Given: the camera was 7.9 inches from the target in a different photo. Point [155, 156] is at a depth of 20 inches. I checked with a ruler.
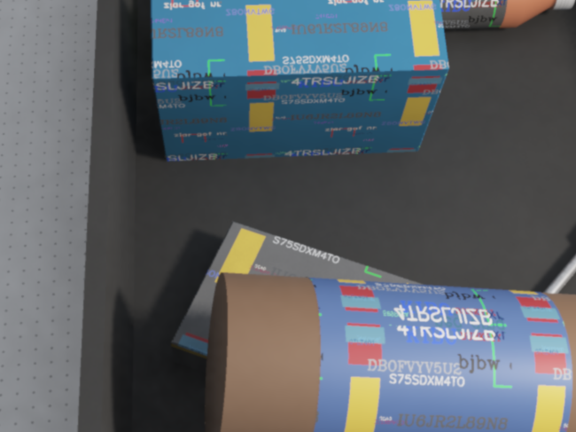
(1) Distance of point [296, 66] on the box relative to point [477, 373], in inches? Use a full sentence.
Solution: Between point [296, 66] on the box and point [477, 373], the distance is 6.4 inches.
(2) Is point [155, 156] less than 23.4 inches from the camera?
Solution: yes
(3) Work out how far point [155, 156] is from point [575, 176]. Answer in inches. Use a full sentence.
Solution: The direct distance between point [155, 156] and point [575, 176] works out to 8.4 inches.
